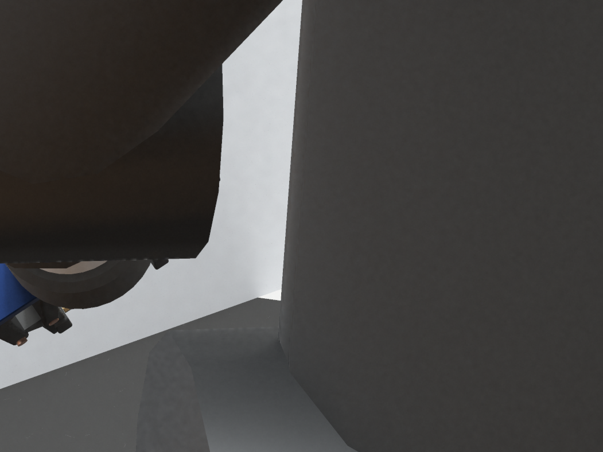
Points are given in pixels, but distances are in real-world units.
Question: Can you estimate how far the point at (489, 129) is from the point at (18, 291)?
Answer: About 17.7 inches apart.

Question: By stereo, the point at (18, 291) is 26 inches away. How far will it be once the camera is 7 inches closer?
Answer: It works out to 19 inches.

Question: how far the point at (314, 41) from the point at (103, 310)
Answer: I get 168.1 inches.

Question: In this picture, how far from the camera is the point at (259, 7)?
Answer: 14.5 inches.

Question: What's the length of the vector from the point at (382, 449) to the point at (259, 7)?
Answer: 5.6 inches

